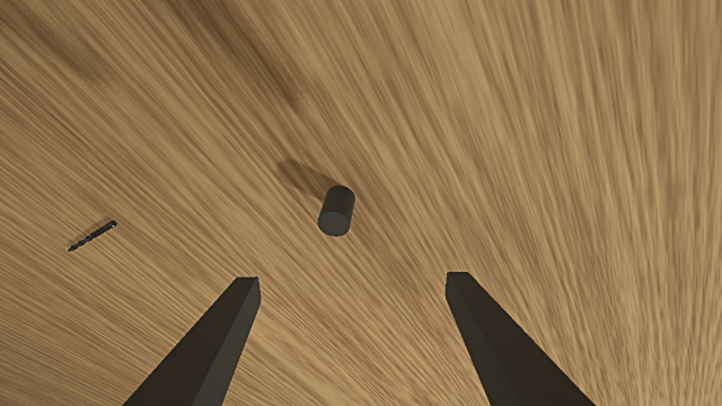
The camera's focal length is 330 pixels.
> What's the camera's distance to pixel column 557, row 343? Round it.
Estimated at 0.24 metres.
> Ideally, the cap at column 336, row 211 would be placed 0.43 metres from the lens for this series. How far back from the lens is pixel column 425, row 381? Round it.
0.3 metres from the camera.
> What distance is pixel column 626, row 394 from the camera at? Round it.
Estimated at 0.27 metres.
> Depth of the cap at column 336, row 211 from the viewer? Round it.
Maybe 0.16 metres.
